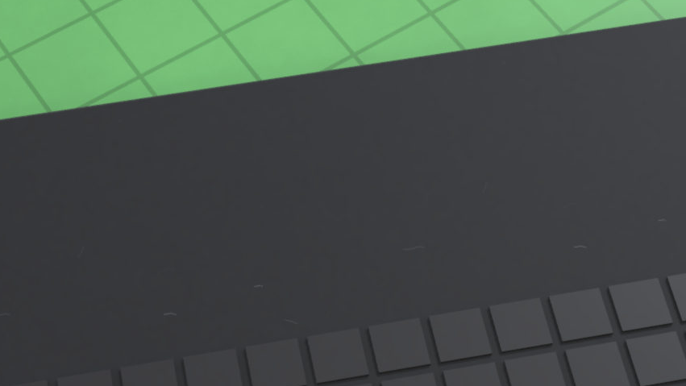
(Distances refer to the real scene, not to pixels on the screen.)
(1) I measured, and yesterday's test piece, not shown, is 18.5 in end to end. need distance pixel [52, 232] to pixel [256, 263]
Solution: 2.6 in
